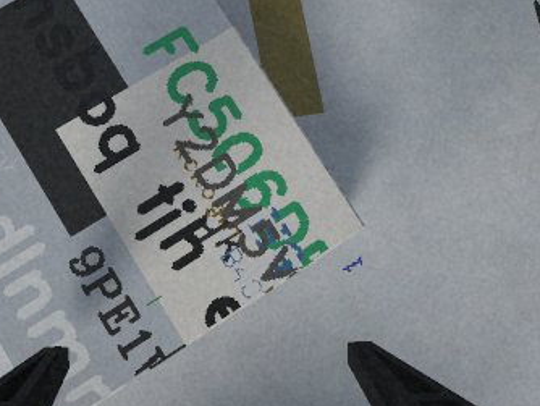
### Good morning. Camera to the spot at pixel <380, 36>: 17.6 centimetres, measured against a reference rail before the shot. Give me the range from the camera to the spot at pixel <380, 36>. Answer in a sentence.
The depth of the spot at pixel <380, 36> is 17.6 centimetres.

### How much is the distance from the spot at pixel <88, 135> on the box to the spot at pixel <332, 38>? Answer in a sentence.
In the real scene, the spot at pixel <88, 135> on the box and the spot at pixel <332, 38> are separated by 8.2 centimetres, point to point.

